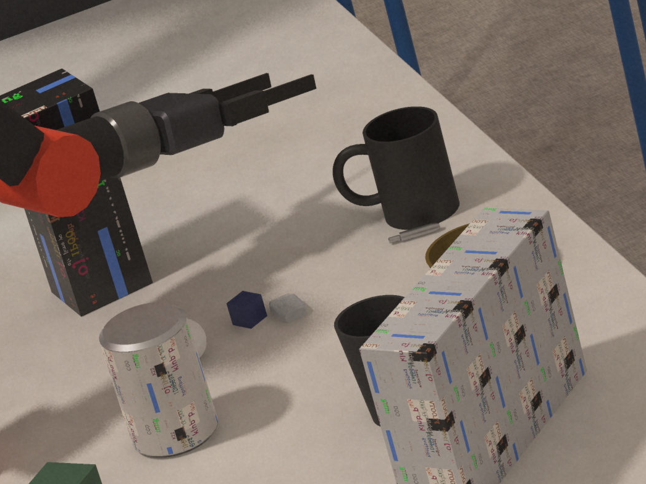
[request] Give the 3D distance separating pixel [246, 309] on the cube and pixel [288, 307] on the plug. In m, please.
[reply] 0.04 m
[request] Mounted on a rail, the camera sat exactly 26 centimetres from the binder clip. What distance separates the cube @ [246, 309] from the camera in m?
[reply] 2.63 m
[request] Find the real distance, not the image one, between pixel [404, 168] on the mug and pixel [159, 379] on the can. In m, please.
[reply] 0.38 m
